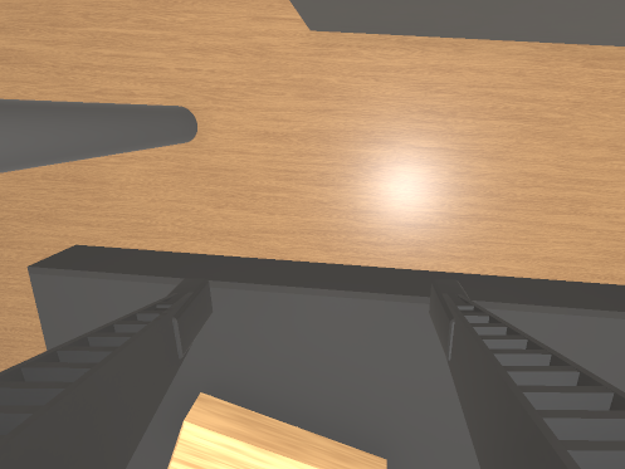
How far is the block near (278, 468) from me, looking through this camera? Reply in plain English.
The distance between the lens and the block near (278, 468) is 0.151 metres.

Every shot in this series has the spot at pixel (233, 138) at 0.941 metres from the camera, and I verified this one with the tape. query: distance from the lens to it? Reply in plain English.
The spot at pixel (233, 138) is at a depth of 0.941 metres.

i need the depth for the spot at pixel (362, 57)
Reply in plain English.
Measured from the camera, the spot at pixel (362, 57) is 0.835 metres away.

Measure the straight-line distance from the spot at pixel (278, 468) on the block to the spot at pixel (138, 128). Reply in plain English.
The segment joining the spot at pixel (278, 468) on the block and the spot at pixel (138, 128) has a length of 0.702 metres.

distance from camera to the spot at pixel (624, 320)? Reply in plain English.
The spot at pixel (624, 320) sits 0.128 metres from the camera.

